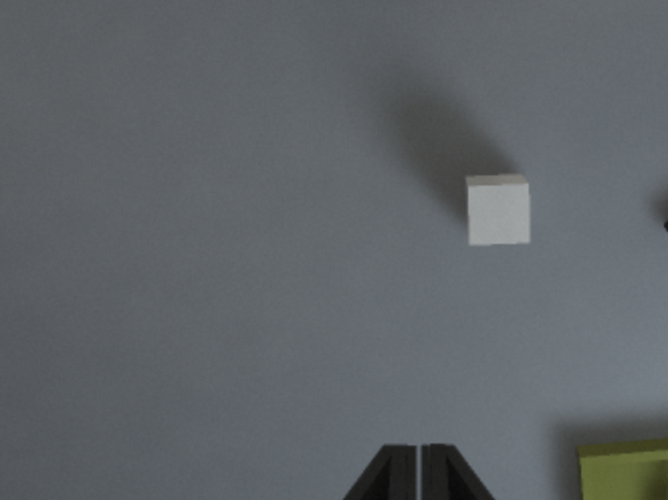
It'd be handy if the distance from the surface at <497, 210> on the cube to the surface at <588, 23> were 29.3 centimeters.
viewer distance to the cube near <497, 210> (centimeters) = 32.7
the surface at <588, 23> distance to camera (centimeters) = 32.3
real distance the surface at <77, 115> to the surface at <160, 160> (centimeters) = 5.1
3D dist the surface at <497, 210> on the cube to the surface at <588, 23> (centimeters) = 11.1
